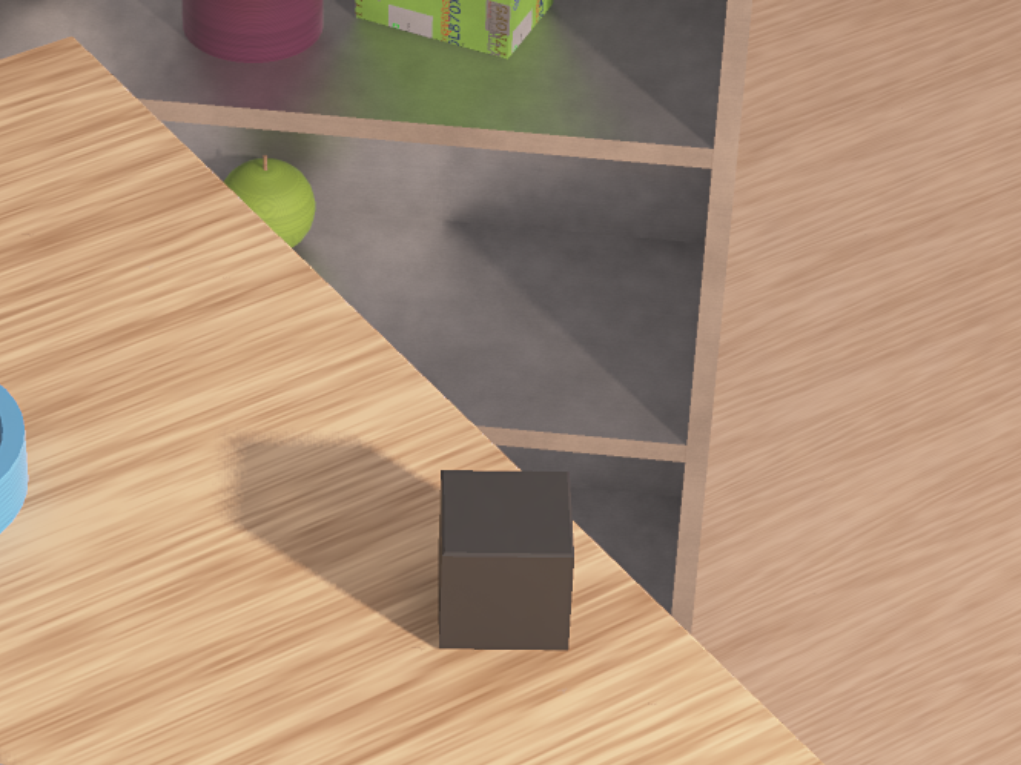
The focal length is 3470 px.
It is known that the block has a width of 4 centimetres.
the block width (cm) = 4
